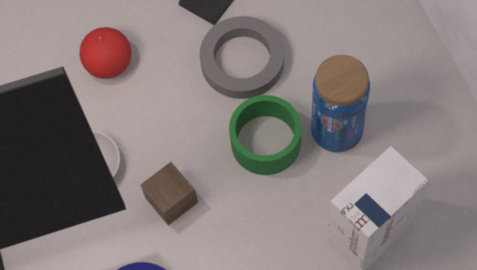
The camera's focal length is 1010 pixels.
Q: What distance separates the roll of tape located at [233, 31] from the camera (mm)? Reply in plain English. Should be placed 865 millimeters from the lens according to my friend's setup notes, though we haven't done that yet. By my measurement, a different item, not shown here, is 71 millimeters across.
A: Approximately 1375 mm.
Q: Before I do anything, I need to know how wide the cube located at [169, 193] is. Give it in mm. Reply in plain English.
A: Roughly 55 mm.
